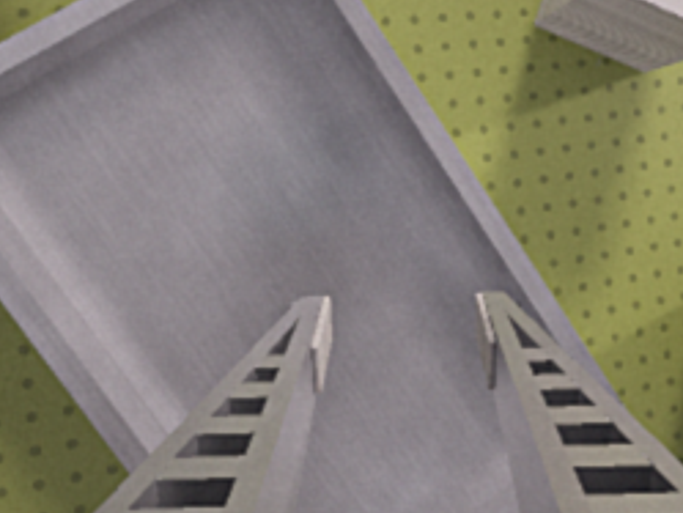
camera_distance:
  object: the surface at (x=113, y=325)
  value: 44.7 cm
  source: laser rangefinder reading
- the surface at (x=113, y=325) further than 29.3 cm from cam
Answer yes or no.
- yes
